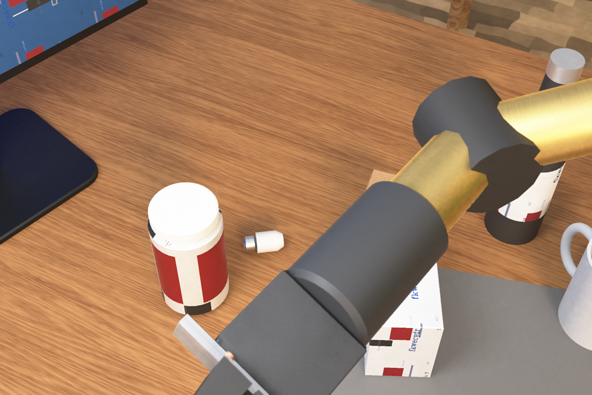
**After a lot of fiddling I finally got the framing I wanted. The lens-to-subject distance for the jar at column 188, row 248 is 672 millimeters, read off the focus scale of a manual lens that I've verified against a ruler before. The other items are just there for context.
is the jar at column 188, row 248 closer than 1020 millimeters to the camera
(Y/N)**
Y.

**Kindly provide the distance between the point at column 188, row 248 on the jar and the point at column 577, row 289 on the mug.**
354 millimeters

